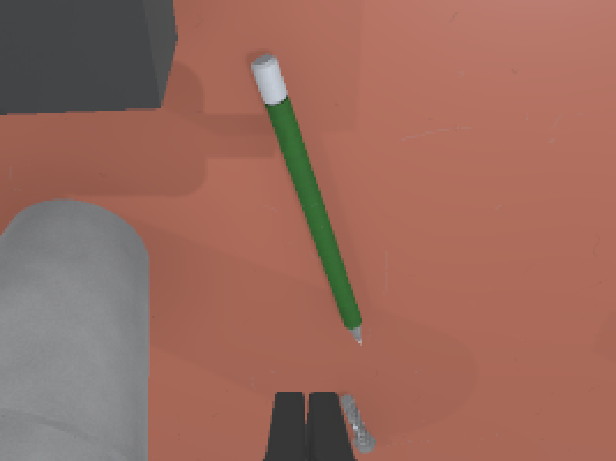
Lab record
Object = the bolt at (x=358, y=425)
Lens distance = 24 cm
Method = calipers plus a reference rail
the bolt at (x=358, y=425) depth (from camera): 24 cm
